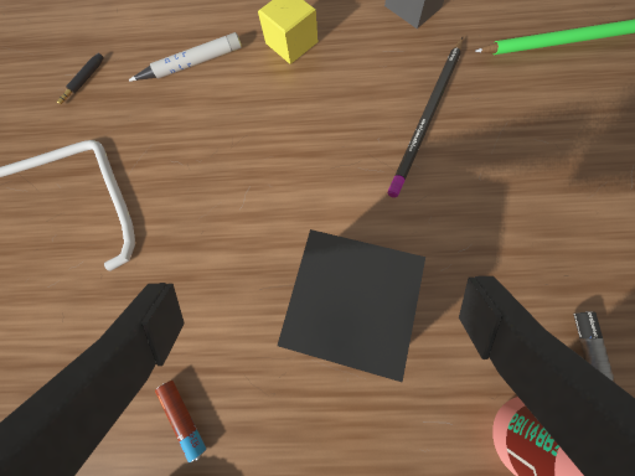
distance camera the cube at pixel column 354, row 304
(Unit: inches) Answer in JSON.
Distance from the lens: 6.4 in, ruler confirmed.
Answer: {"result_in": 6.4}
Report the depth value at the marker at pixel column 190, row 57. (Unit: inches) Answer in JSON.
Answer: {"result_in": 10.9}
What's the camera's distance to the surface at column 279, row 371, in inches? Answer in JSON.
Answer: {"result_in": 8.4}
